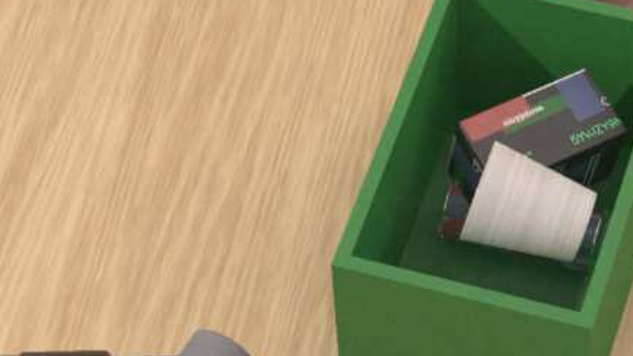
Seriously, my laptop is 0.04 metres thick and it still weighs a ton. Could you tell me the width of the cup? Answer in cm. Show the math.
Distance ≈ 184.2 cm
Edge pixels: (478, 190), (585, 228)
Apparent size = √((585 - 478)² + (228 - 190)²) = 114 px
Focal length ≈ 2450 px
Real size = distance × apparent size / focal length = 184.2 × 114 / 2450 = 8.6 cm
